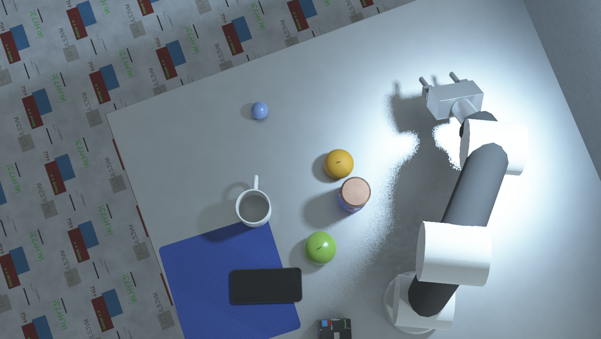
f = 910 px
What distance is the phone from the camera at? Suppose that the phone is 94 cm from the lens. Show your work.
Depth ≈ 94.0 cm (given)
Answer: 94.0 cm
